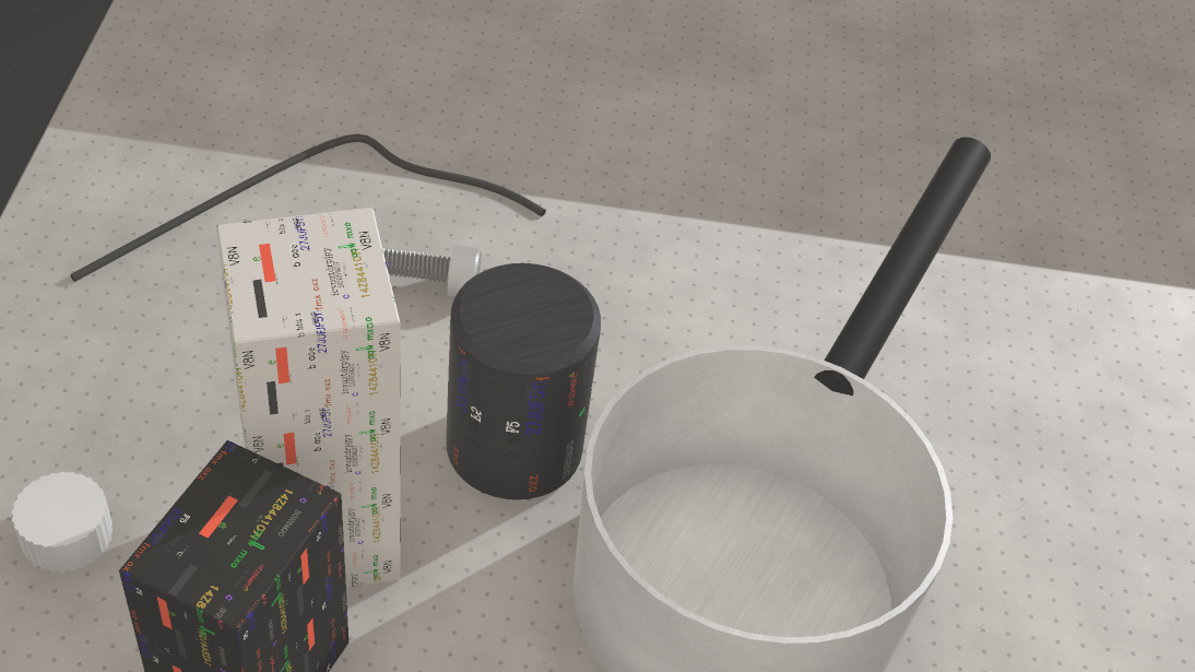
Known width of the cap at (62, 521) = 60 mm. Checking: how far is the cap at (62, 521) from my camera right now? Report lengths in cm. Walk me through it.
Physical size = 6.0 cm (from the question)
Endpoints: (17, 536), (107, 506)
Apparent size = √((107 - 17)² + (536 - 506)²) = 95 px
Focal length ≈ 1550 px
Distance from the camera = focal length · physical size / apparent size = 1550 · 6.0 / 95 = 97.9 cm
